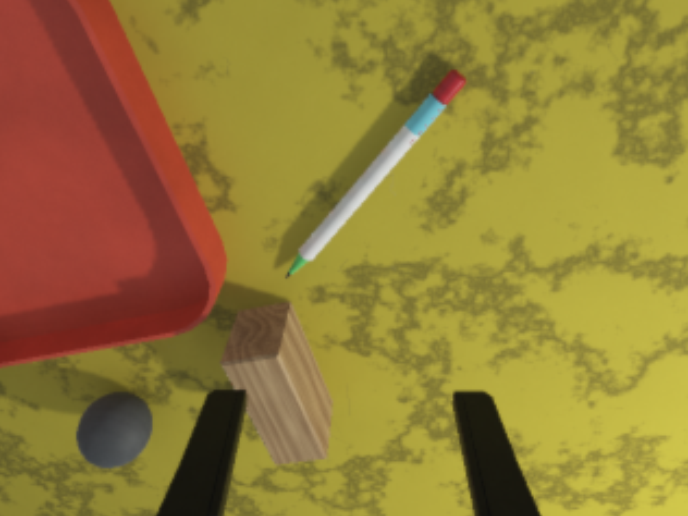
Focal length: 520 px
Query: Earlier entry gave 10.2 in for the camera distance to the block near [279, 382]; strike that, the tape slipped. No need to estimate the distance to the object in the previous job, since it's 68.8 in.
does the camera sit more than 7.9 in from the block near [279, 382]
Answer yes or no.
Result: Yes.
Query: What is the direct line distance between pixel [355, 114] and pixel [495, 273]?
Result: 4.2 in.
